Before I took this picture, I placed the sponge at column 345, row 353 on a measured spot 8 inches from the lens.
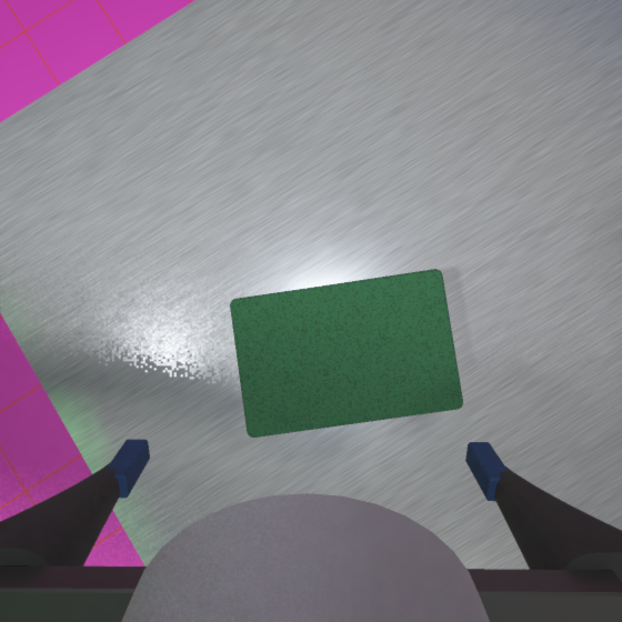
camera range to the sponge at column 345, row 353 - 8 inches
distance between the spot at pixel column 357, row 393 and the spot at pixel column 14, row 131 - 10 inches
